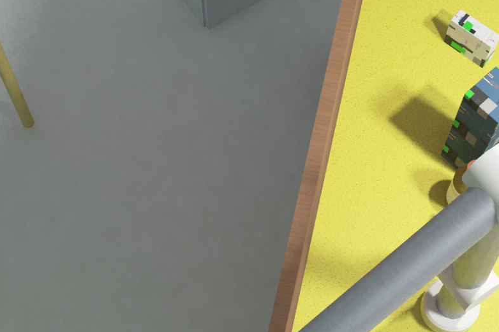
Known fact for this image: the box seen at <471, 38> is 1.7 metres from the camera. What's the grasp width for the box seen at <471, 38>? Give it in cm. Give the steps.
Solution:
Depth = 170.0 cm, as given
Opposite edges: (449, 23), (492, 53)
Apparent size = √((492 - 449)² + (53 - 23)²) = 52 px
Focal length ≈ 1040 px
Physical size = depth · apparent size / focal length = 170.0 · 52 / 1040 = 8.5 cm
